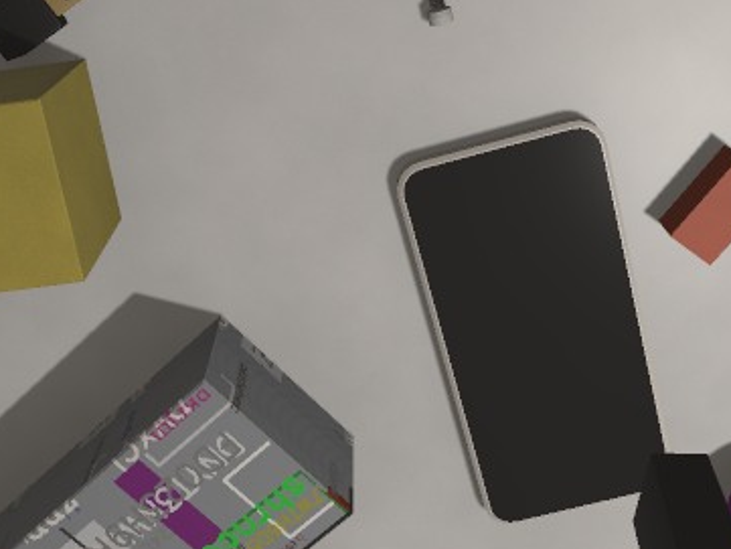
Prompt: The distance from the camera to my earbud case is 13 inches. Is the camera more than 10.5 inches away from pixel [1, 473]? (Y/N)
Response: Y

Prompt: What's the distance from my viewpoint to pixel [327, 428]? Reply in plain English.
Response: Seen from the camera, pixel [327, 428] lies at a depth of 15 inches.

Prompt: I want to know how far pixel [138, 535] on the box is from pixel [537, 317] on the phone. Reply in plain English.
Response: A string stretched from pixel [138, 535] on the box to pixel [537, 317] on the phone would measure 5.9 inches.

